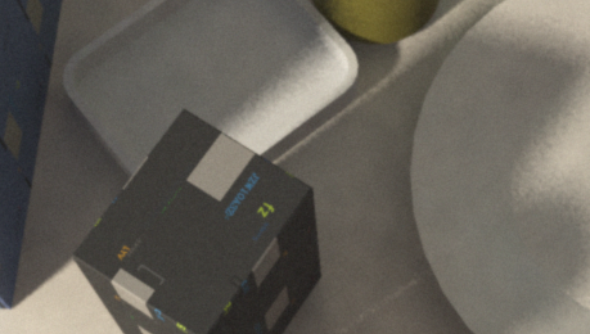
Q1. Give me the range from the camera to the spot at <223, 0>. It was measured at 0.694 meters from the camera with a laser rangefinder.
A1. 0.694 meters.

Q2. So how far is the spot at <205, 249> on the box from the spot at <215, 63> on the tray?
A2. Roughly 0.182 meters.

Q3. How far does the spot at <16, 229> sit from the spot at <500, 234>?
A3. Roughly 0.228 meters.

